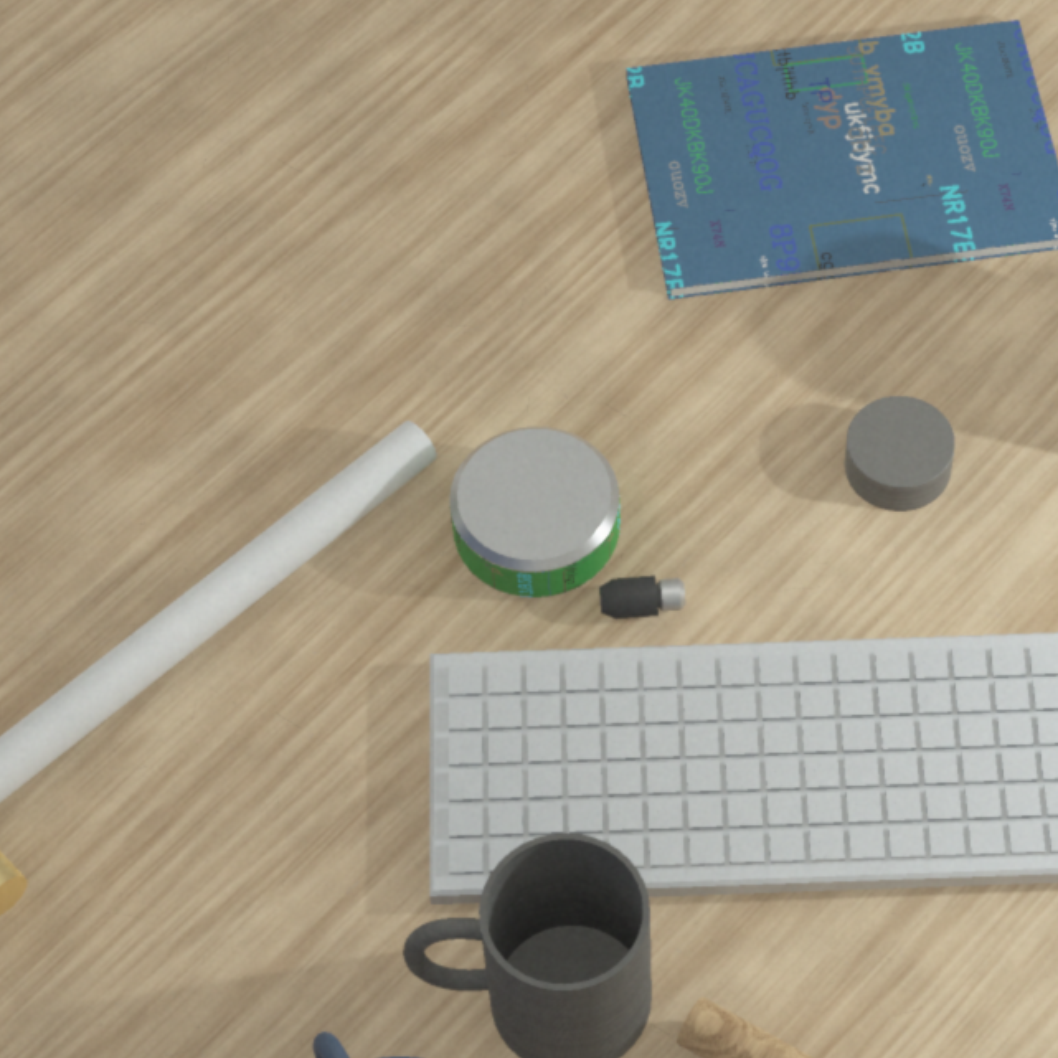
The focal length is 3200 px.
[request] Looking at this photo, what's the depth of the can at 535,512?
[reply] ~159 cm
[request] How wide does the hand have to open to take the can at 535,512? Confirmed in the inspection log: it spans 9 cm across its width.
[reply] 9 cm
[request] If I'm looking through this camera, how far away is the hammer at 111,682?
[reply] ~167 cm
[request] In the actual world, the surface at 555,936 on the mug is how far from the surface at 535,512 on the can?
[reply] ~23 cm
